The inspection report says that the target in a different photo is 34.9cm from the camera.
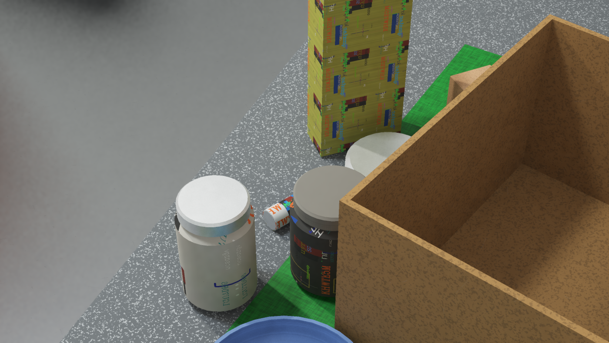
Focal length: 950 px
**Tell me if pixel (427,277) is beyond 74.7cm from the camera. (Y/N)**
N.

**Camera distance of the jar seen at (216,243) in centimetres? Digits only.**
74

